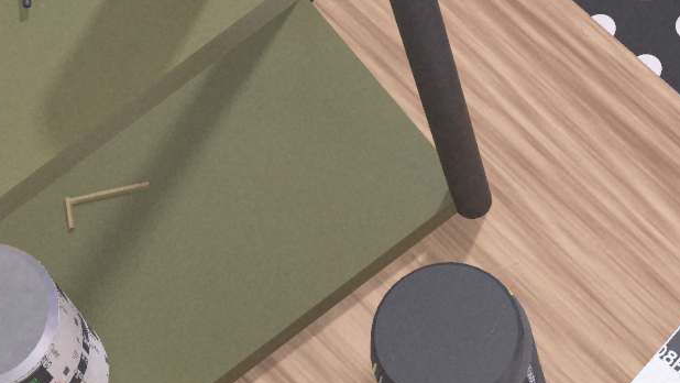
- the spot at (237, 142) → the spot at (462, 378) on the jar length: 10.1 inches
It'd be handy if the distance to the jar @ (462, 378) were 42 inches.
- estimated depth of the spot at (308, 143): 53.2 inches
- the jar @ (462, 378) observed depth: 45.4 inches
